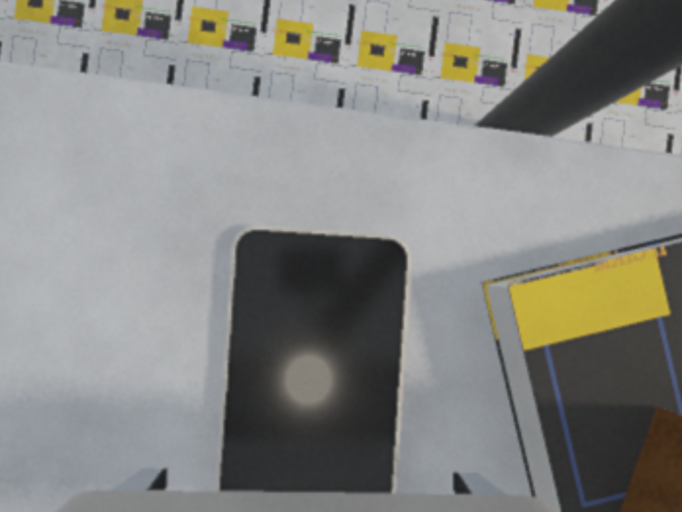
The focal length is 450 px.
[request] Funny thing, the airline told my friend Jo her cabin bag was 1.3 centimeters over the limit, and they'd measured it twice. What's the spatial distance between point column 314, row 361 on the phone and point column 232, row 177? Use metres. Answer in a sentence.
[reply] The segment joining point column 314, row 361 on the phone and point column 232, row 177 has a length of 0.086 m.
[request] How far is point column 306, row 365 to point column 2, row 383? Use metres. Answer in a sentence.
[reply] Measured in 3D, the distance from point column 306, row 365 to point column 2, row 383 is 0.13 m.
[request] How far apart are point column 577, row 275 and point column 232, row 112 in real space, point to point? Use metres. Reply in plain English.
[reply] Straight-line distance, point column 577, row 275 to point column 232, row 112: 0.154 m.
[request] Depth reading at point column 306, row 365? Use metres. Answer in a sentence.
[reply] In camera coordinates, point column 306, row 365 has a depth of 0.185 m.
